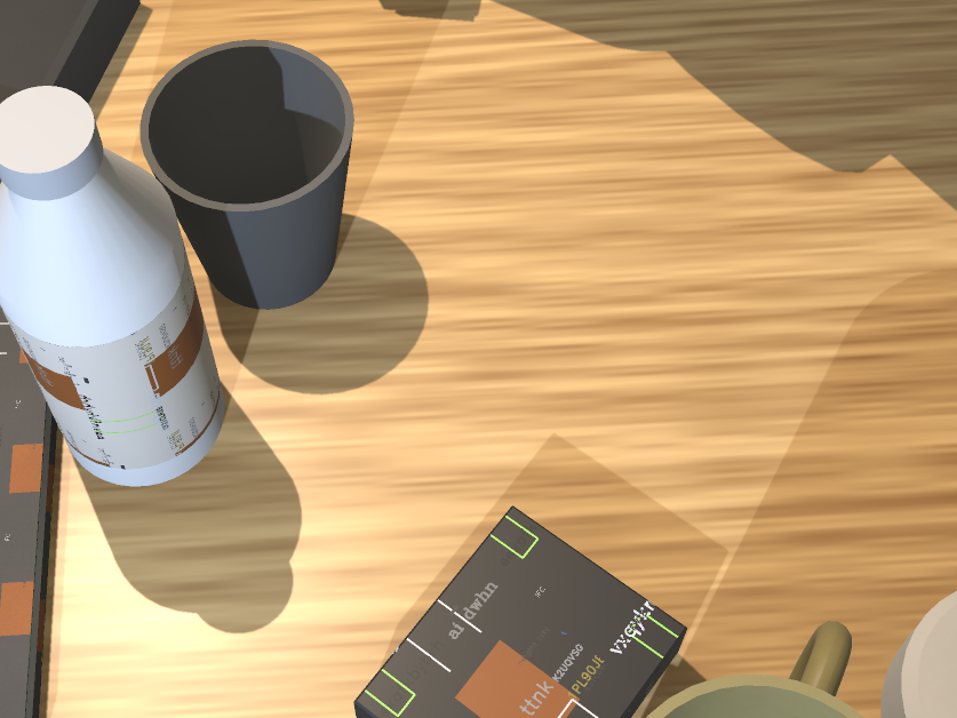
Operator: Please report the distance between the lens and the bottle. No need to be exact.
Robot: 0.46 m.
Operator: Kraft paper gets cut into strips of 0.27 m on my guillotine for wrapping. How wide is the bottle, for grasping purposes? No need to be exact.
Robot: 0.06 m.
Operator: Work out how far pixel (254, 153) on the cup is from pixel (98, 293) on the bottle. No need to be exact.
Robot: 0.16 m.
